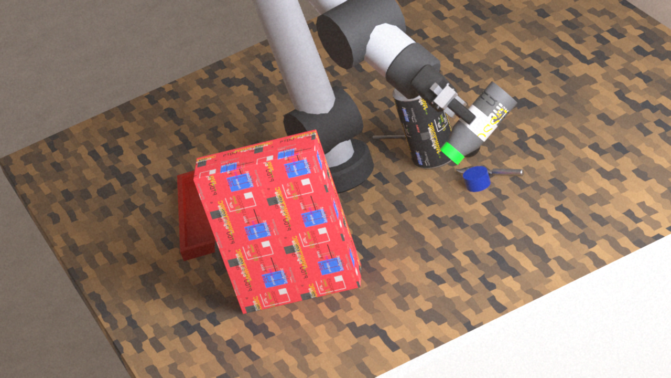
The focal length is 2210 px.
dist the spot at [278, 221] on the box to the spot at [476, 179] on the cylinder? 32 cm
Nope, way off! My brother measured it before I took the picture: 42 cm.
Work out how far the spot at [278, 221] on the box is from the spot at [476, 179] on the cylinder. 42 cm
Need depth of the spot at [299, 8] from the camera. 404 cm
